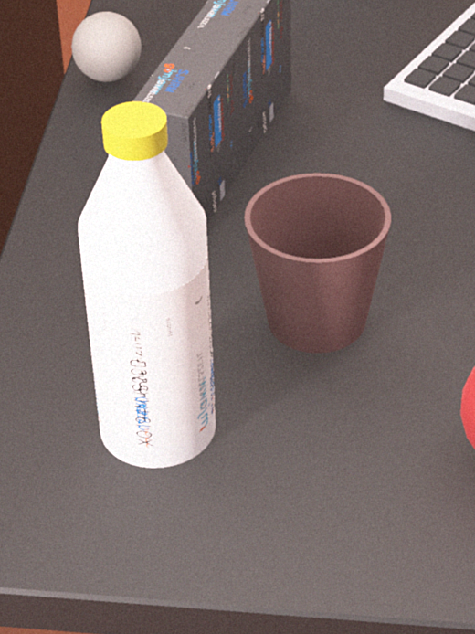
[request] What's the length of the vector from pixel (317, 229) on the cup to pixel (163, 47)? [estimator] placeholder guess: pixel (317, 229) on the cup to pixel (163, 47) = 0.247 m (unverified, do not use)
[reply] Roughly 0.29 m.
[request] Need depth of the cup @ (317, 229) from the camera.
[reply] About 0.969 m from the camera.
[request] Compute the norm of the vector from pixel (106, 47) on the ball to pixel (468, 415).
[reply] ~0.417 m
